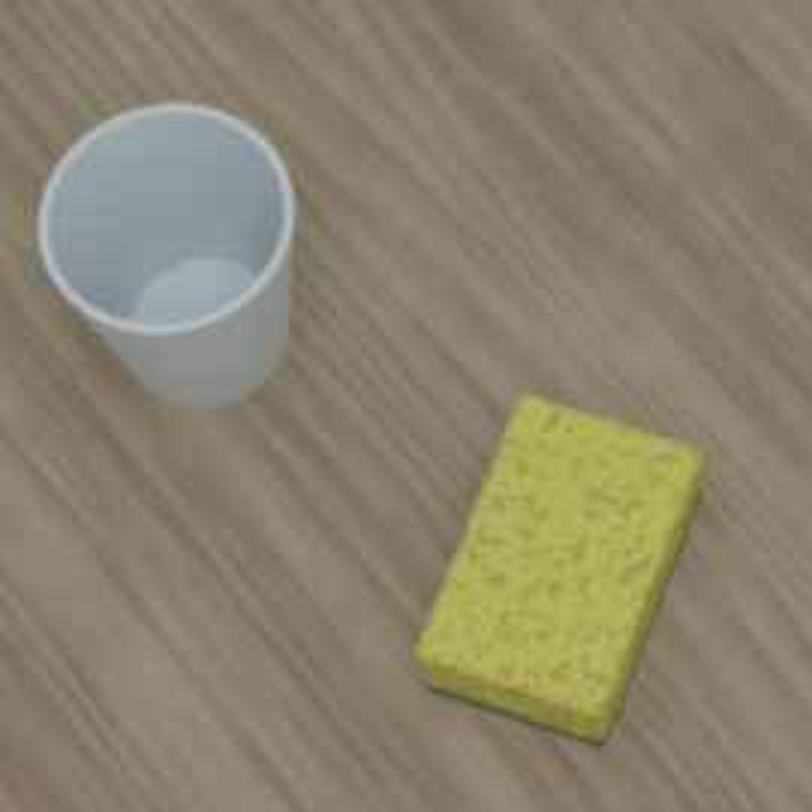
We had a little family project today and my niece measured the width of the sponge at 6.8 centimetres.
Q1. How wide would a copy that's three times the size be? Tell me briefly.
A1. That would be 20.4 centimetres.

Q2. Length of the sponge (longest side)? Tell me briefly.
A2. 10.5 centimetres.

